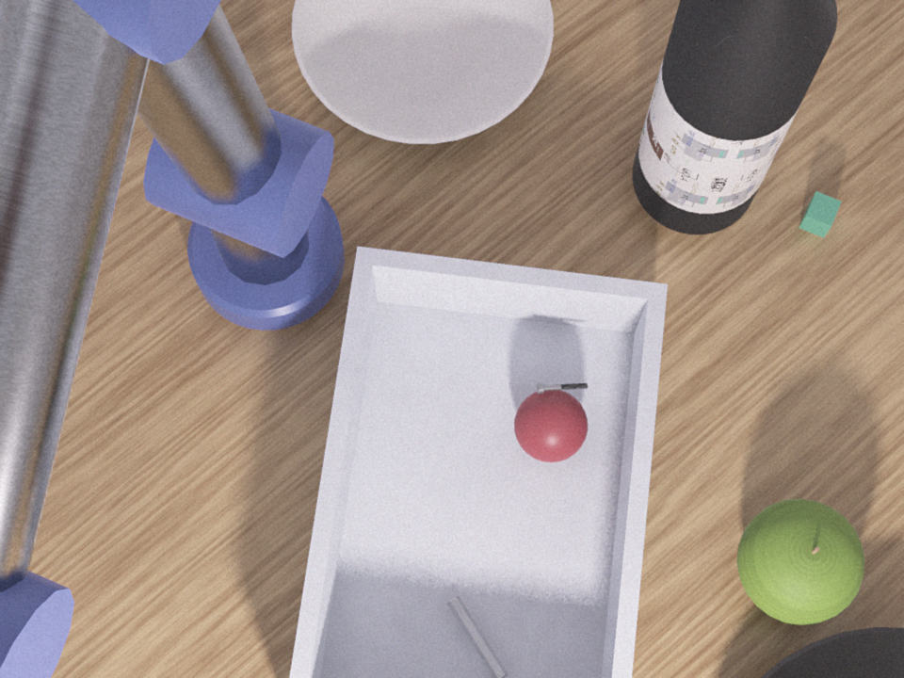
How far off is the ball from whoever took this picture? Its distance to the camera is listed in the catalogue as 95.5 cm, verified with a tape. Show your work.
Depth ≈ 95.5 cm, as given
No estimate is needed, so the answer is 95.5 cm.
